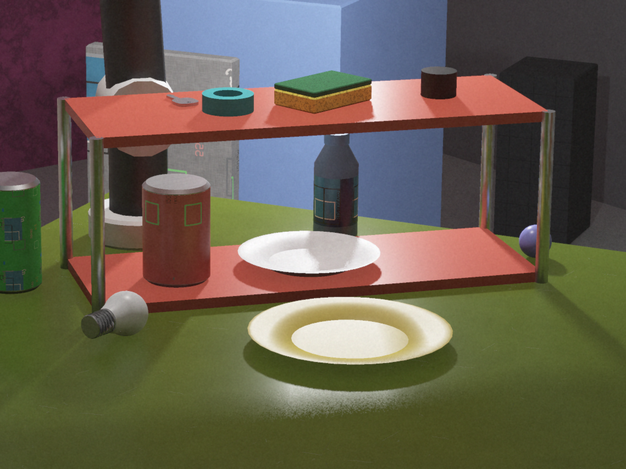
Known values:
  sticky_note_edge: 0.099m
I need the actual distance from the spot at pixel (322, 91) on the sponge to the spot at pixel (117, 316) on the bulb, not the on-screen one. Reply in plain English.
Taking depth into account, the spot at pixel (322, 91) on the sponge and the spot at pixel (117, 316) on the bulb are 0.35m apart.

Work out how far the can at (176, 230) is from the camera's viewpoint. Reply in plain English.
Relative to the camera, the can at (176, 230) sits at a depth of 2.53m.

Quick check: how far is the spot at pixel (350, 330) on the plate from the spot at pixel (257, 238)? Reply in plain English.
A string stretched from the spot at pixel (350, 330) on the plate to the spot at pixel (257, 238) would measure 0.27m.

